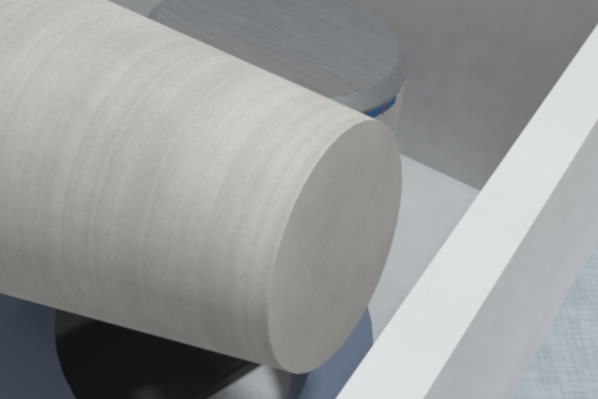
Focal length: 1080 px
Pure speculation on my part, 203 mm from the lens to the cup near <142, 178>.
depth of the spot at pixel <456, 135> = 417 mm.
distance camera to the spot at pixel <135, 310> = 239 mm.
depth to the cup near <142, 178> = 225 mm.
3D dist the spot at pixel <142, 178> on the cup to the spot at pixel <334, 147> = 41 mm.
